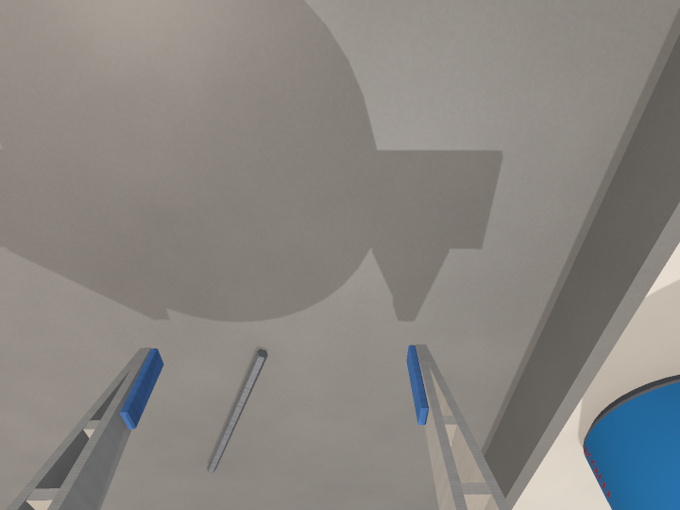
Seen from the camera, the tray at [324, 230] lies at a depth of 9.9 cm.
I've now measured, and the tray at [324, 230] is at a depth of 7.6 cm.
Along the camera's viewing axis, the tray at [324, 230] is 7.6 cm out.
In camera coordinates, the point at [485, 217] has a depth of 7.4 cm.
